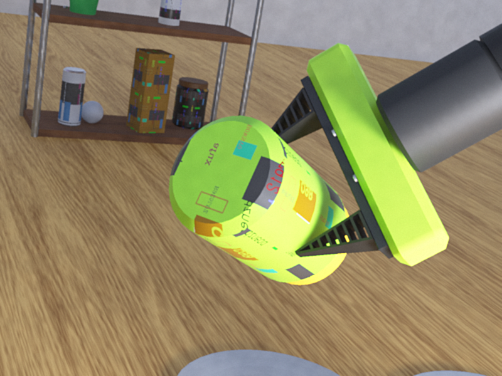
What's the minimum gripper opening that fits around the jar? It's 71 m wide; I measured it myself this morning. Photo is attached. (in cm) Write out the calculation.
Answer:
71 m can't be right, so I'll go by the picture.
Depth ≈ 48.9 cm
Edge pixels: (220, 248), (303, 160)
Size in pixels = √((303 − 220)² + (248 − 160)²) = 121 px
Focal length ≈ 850 px
Physical size = depth × size in pixels ÷ focal length = 48.9 × 121 ÷ 850 = 7.0 cm
